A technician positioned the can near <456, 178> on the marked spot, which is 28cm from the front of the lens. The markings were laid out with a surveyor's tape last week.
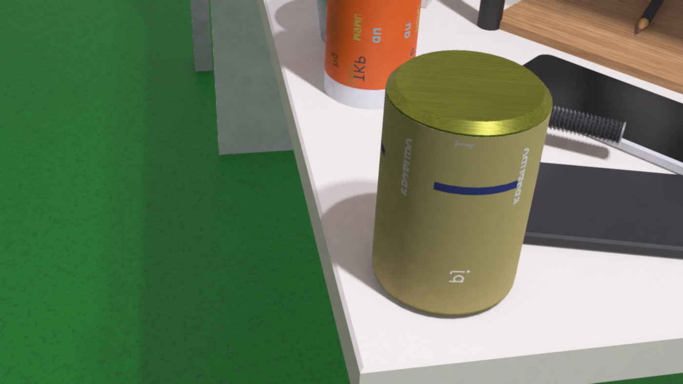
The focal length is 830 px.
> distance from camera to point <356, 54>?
Approximately 43cm.
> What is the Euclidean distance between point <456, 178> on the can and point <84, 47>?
Approximately 191cm.
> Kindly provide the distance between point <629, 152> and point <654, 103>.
Approximately 5cm.
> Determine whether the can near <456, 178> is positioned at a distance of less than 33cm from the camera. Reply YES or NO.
YES.
